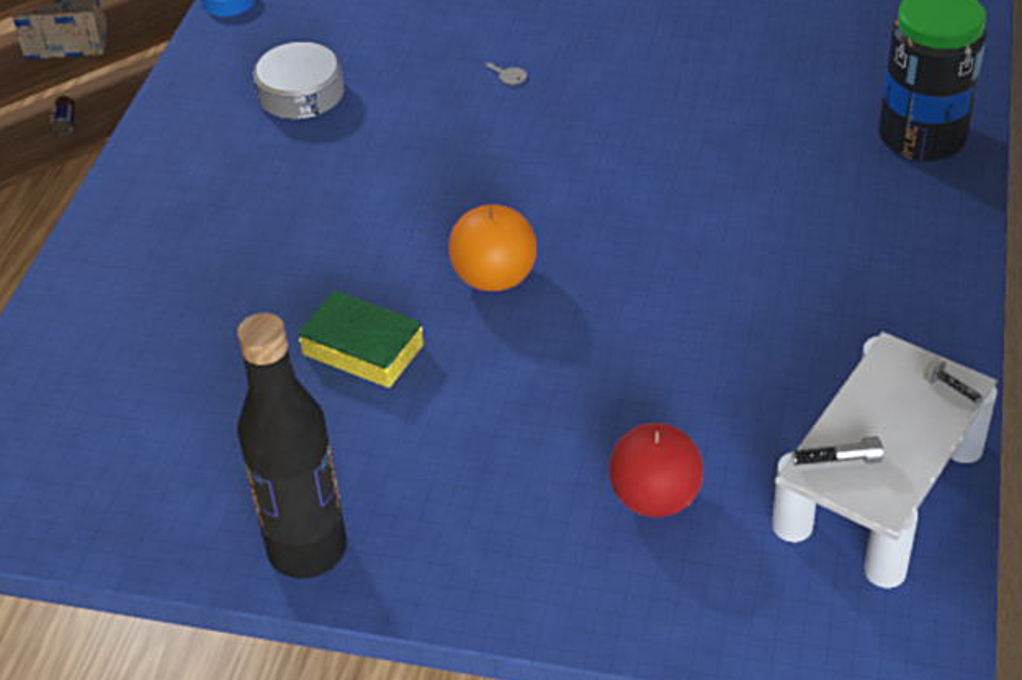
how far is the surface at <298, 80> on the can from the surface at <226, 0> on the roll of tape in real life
0.19m
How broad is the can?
0.08m
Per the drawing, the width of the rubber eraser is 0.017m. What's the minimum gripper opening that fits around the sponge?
0.06m
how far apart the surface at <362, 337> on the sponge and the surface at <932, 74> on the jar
0.55m
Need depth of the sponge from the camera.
1.36m
